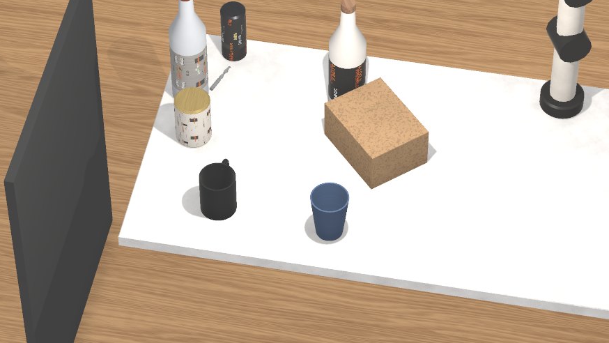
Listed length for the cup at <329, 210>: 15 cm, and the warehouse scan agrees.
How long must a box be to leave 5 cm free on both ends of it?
25 cm
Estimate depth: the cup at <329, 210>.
607 cm
